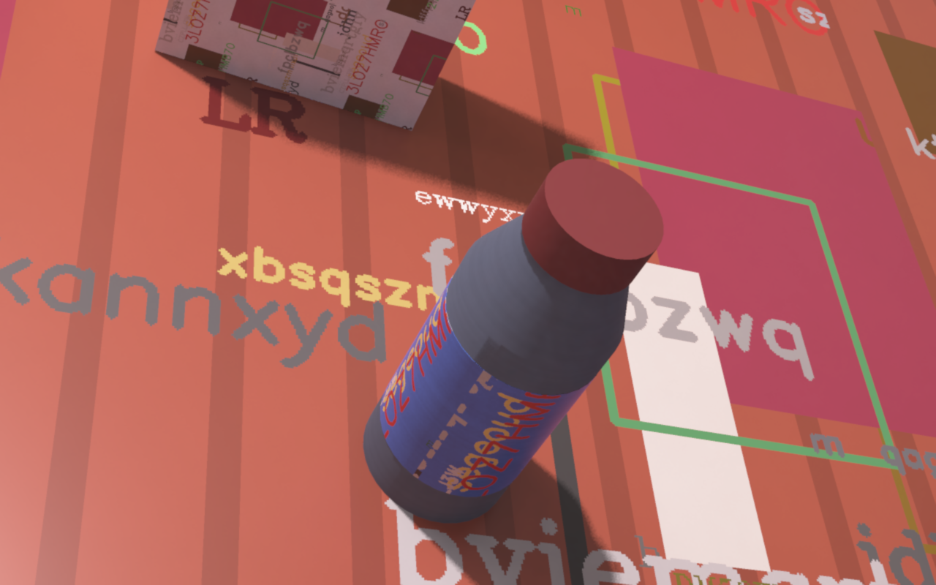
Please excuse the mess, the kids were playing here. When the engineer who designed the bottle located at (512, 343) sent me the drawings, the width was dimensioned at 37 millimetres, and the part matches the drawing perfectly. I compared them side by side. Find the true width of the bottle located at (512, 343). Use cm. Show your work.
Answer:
Physical size = 3.7 cm (given)
There's nothing to calculate: the width is 3.7 cm.
